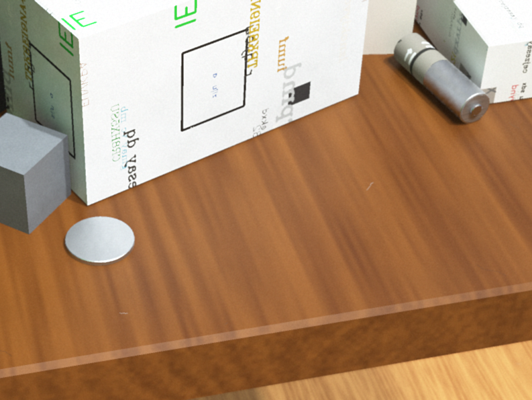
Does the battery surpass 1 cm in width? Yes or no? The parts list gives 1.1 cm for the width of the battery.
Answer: yes
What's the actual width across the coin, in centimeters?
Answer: 2
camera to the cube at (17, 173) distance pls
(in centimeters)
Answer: 37
